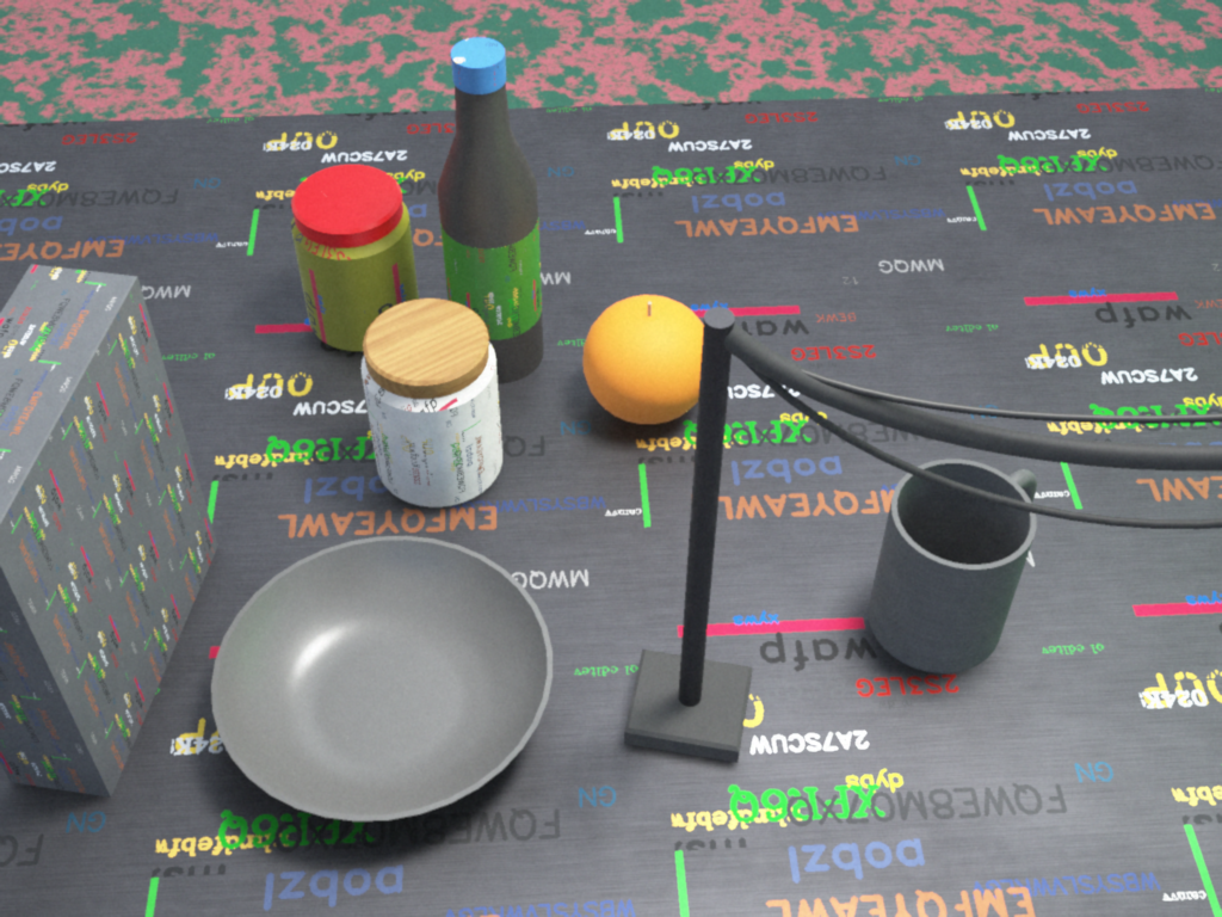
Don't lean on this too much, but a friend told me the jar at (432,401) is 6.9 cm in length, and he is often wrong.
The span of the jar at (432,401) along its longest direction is 12.4 cm.
